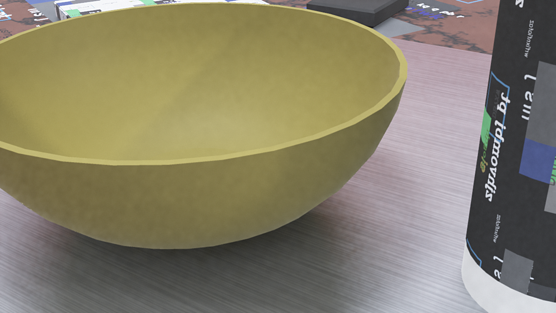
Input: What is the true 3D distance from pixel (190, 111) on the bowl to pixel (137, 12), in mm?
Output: 59 millimetres.
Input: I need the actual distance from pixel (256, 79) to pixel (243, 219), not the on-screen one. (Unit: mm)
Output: 148 millimetres.
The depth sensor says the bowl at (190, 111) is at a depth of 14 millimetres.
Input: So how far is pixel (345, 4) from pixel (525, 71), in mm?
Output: 373 millimetres.
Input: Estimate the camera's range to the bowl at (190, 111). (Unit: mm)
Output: That 14 millimetres doesn't fit this picture. I'd estimate 354 millimetres.
